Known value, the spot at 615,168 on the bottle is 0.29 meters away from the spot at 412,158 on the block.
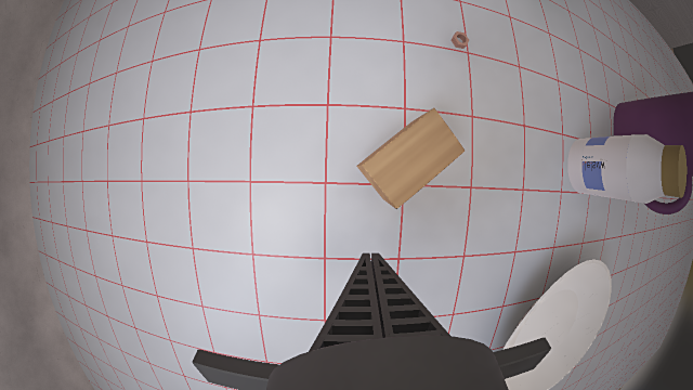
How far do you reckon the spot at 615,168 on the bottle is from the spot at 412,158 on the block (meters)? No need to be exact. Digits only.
0.29

